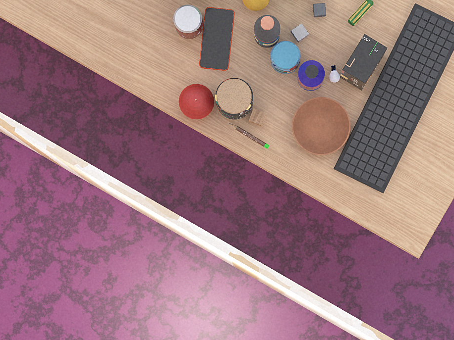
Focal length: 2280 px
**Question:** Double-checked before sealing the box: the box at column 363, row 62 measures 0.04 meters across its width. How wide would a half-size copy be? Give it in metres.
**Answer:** 0.02 meters

